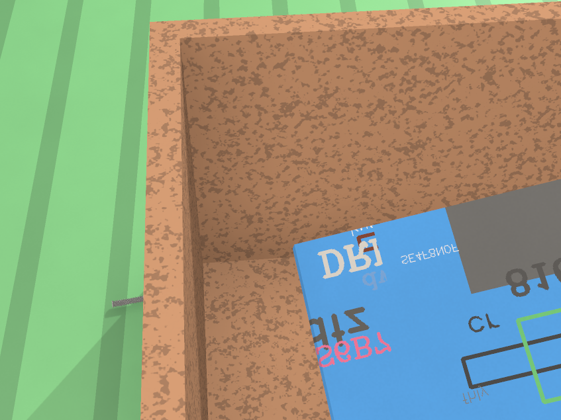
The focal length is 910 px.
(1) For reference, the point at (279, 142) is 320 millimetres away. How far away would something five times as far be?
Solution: 1600 millimetres.
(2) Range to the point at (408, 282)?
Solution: Approx. 242 millimetres.
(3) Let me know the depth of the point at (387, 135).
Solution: Approx. 322 millimetres.
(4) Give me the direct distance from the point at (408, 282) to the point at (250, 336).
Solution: Approx. 112 millimetres.
